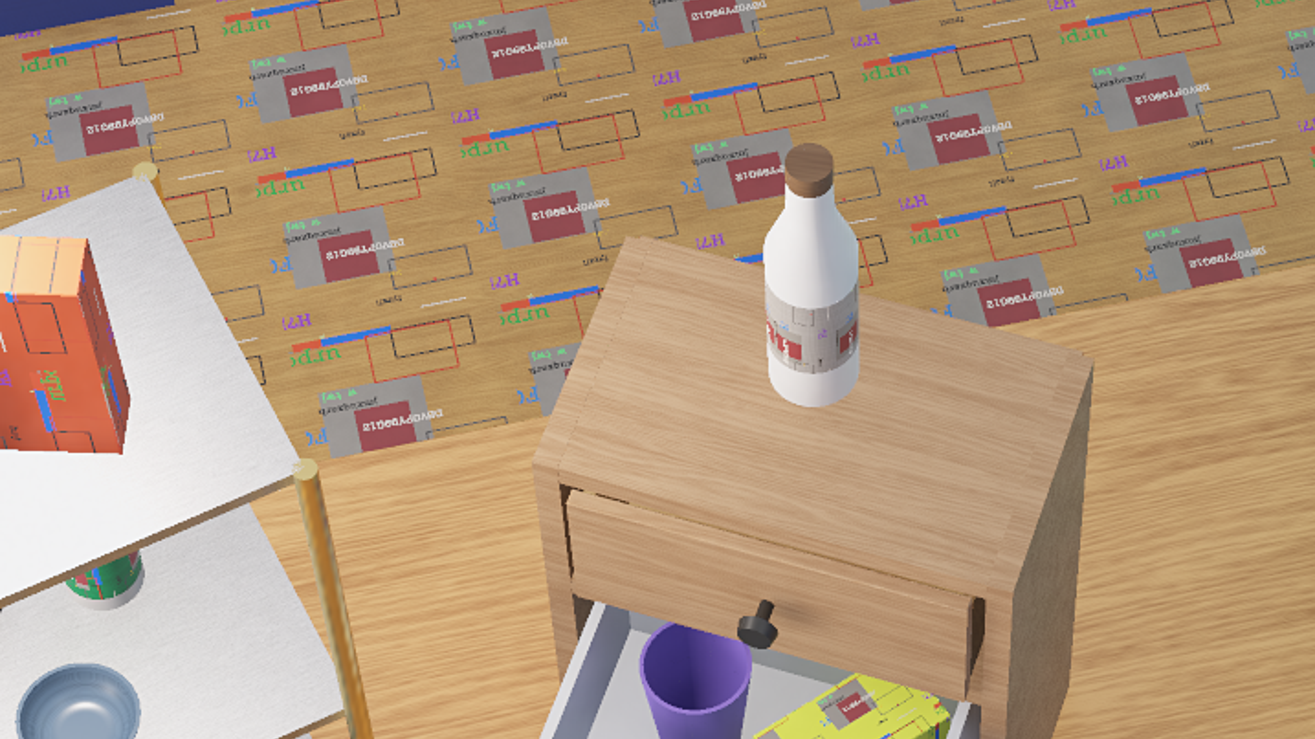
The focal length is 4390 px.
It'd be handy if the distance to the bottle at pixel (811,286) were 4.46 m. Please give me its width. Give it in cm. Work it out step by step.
Depth ≈ 277.7 cm
Endpoints: (765, 275), (857, 275)
Apparent span = 857 − 765 = 92 px
Physical span = depth × apparent span ÷ focal length = 277.7 × 92 ÷ 4390 = 5.8 cm
